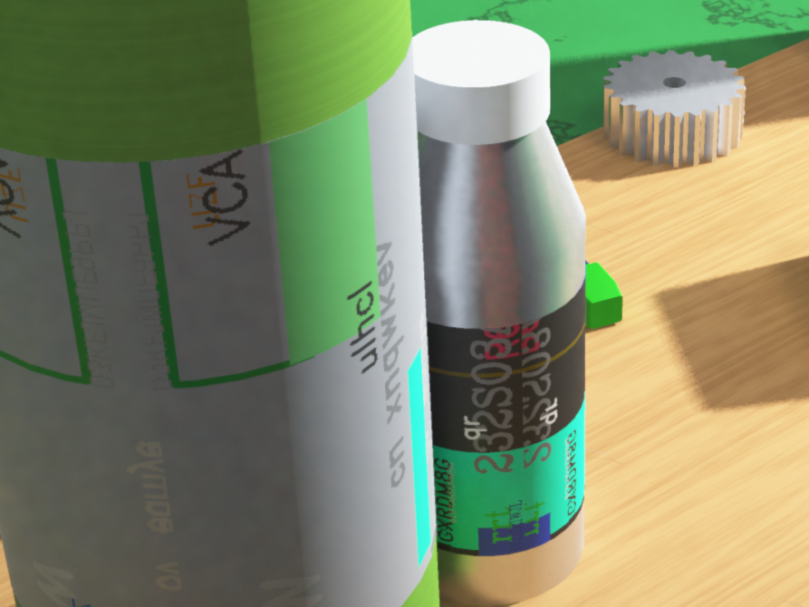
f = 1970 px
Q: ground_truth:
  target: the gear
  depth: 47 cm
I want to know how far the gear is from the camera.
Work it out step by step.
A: Distance ≈ 47.0 cm (given)
There's nothing to calculate: the depth is 47.0 cm.
